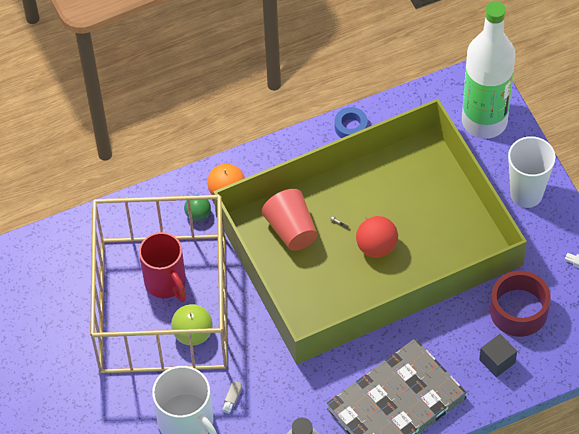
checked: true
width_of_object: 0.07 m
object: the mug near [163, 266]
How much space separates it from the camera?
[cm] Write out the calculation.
Physical size = 7.0 cm (given)
Opposite edges: (142, 270), (183, 265)
Size in the image = sqrt((183 - 142)^2 + (270 - 265)^2) = 41 px
Focal length: about 2130 px
Distance = focal length * physical size / size in the image = 2130 * 7.0 / 41 = 363.7 cm
